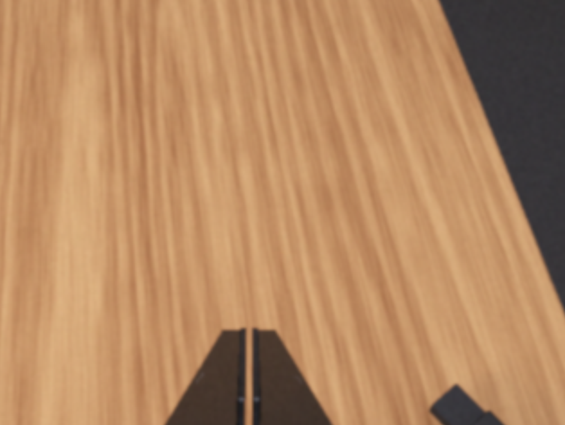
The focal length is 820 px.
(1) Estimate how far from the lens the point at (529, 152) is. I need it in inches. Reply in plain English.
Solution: The distance from the camera to the point at (529, 152) is 60.7 inches.
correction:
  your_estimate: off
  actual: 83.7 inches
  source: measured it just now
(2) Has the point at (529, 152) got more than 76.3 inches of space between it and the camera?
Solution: yes
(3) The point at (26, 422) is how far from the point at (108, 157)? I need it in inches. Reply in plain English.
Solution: The 3D distance between the point at (108, 157) and the point at (26, 422) comes to 7.8 inches.
